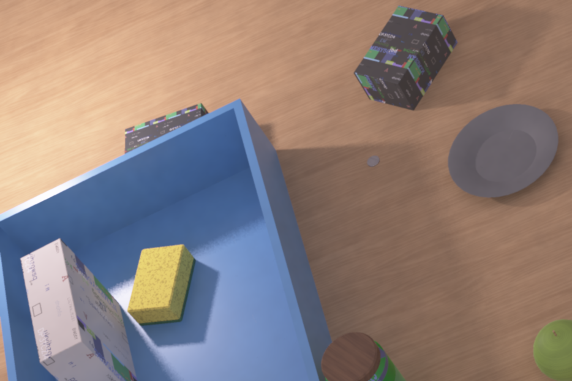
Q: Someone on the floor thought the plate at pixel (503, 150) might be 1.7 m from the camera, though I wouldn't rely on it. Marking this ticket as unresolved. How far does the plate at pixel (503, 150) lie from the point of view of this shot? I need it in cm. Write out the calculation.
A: True span ≈ 15.3 cm
Opposite edges: (451, 176), (554, 124)
Span in the image = √((554 - 451)² + (176 - 124)²) = 115 px
Focal length ≈ 1730 px
Distance from the camera = focal length · true span / span in the image = 1730 · 15.3 / 115 = 230.2 cm
